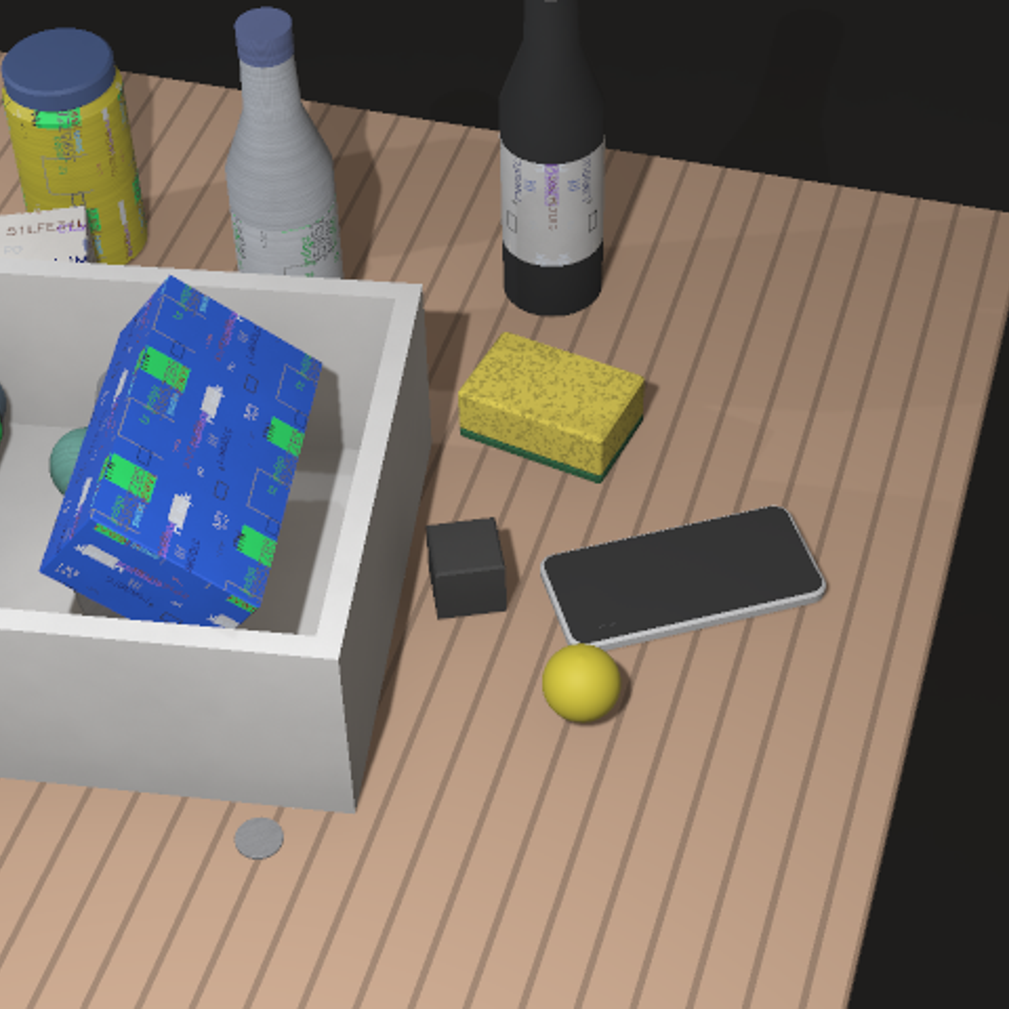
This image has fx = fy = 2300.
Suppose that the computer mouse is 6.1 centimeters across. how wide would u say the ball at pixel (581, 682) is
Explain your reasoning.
Distance from the camera ≈ 114.6 cm
Endpoints: (543, 683), (619, 683)
Apparent size = 619 − 543 = 76 px
True size = distance from the camera × apparent size ÷ focal length = 114.6 × 76 ÷ 2300 = 3.8 cm
